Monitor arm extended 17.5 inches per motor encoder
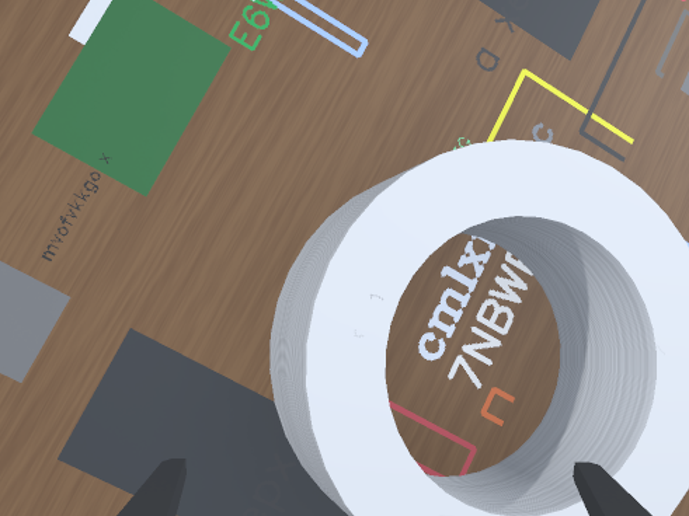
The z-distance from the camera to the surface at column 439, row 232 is 7.8 inches.
